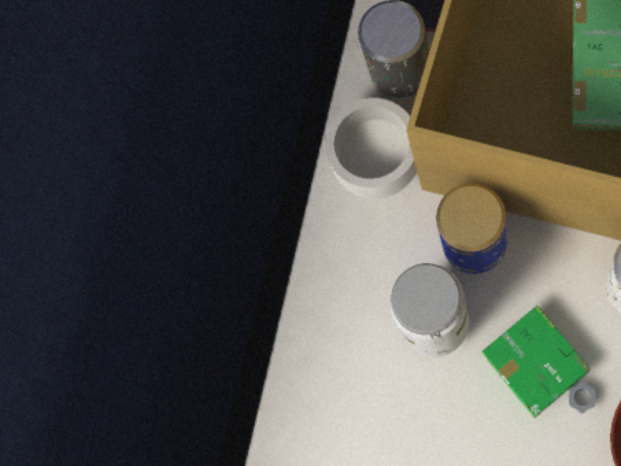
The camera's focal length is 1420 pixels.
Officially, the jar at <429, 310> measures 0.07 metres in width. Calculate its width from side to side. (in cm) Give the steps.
Actual span = 7.0 cm (your figure)
So the width is 7.0 cm.
